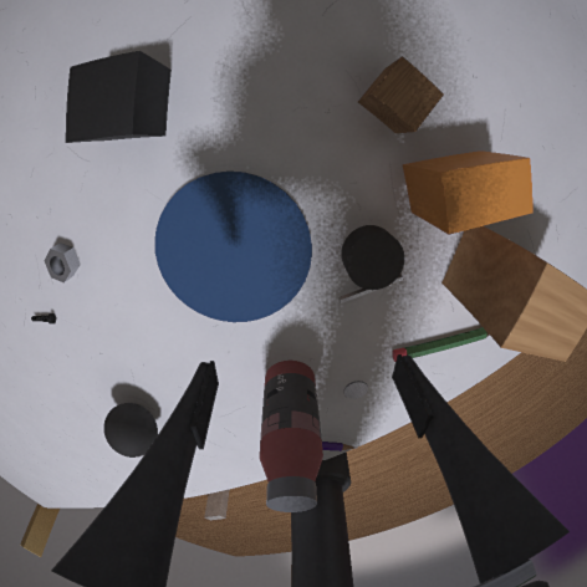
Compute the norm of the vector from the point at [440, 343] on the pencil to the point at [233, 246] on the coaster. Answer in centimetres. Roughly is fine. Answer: 18 cm.
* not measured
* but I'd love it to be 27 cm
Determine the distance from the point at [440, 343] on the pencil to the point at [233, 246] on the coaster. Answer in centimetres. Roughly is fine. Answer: 18 cm.
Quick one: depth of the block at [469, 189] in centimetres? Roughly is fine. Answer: 12 cm.
